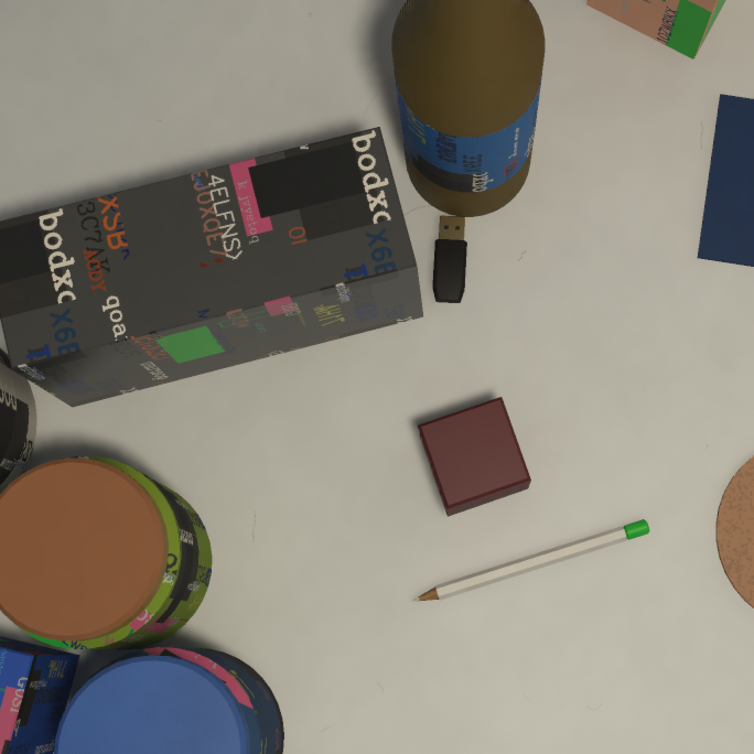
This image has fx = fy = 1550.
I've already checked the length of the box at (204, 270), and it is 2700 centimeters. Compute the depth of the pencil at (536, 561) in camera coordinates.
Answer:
71 centimeters
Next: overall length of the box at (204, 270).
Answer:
It looks closer to 17 centimeters, so I'd double-check that 2700 centimeters.
